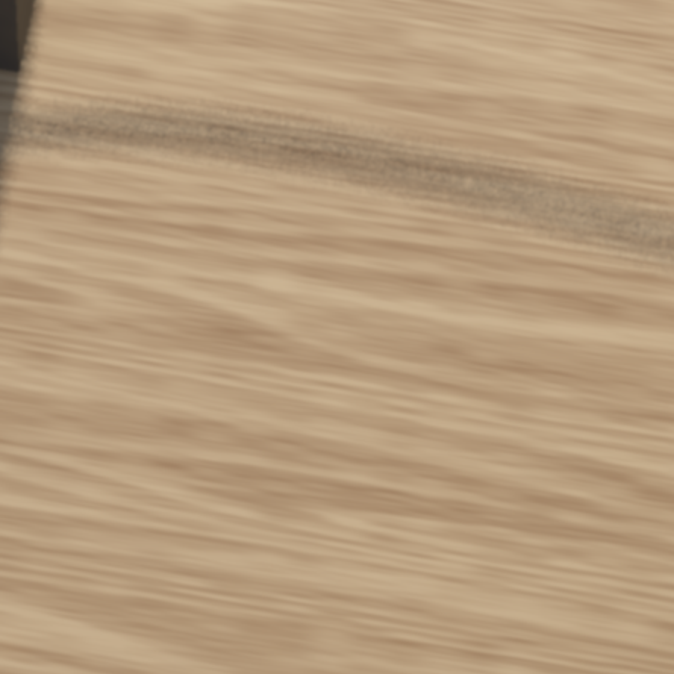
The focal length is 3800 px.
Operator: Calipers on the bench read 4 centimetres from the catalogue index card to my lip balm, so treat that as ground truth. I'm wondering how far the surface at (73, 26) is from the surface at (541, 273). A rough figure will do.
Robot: ~11 centimetres.
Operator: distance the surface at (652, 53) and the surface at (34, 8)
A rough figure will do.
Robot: ~13 centimetres.
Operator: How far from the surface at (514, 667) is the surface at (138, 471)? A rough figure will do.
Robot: ~8 centimetres.
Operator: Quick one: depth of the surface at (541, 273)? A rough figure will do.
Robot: ~75 centimetres.
